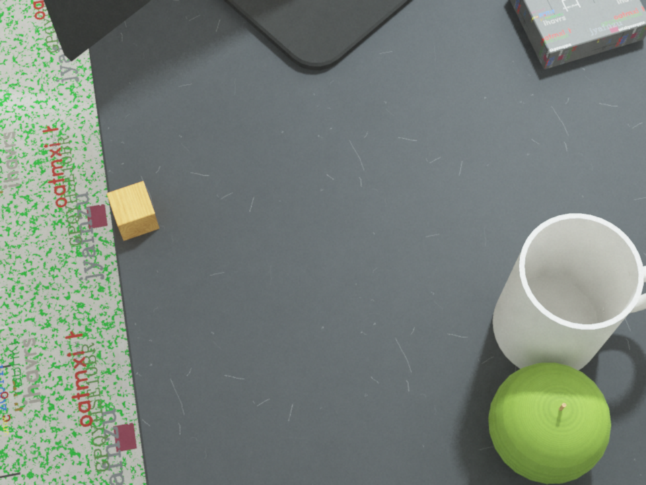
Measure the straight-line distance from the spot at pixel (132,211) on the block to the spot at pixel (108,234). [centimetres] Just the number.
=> 81.5
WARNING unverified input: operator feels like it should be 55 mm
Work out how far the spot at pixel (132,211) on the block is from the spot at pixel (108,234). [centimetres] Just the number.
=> 81.5
